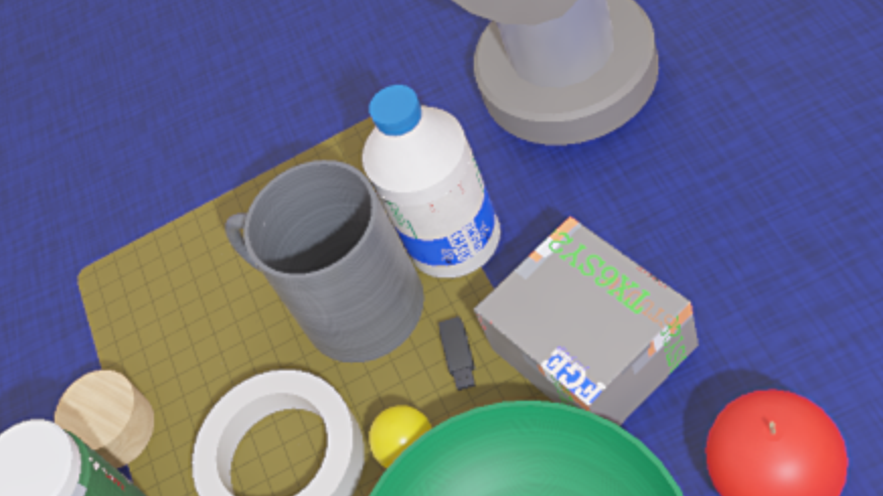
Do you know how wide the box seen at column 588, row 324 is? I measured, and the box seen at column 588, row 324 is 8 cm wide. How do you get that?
Real size = 8.0 cm, as given
So the width is 8.0 cm.
